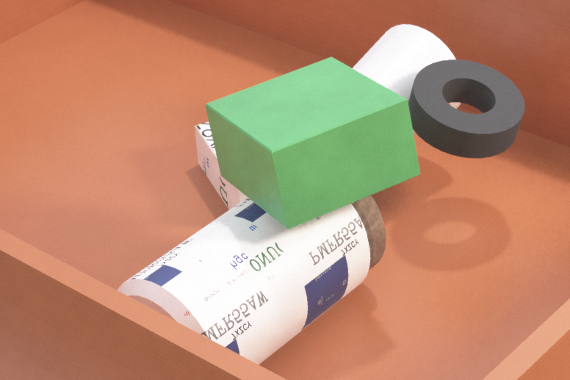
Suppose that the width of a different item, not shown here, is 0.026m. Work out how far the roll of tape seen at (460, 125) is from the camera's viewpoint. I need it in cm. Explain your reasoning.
True span ~ 6.5 cm
Opposite edges: (411, 91), (518, 126)
Span in pixels = sqrt((518 - 411)**2 + (126 - 91)**2) = 113 px
Focal length ~ 1600 px
Distance = focal length * true span / span in pixels = 1600 * 6.5 / 113 = 92.0 cm
